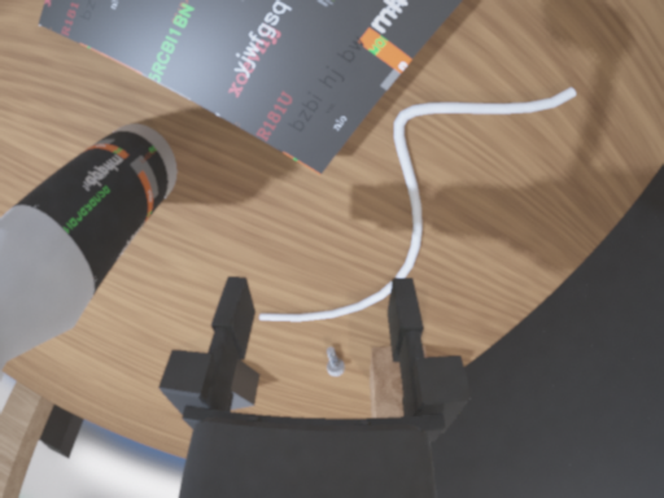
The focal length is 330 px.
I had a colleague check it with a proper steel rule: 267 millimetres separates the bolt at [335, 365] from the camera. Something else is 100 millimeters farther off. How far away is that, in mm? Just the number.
367

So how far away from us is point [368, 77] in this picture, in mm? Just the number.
119

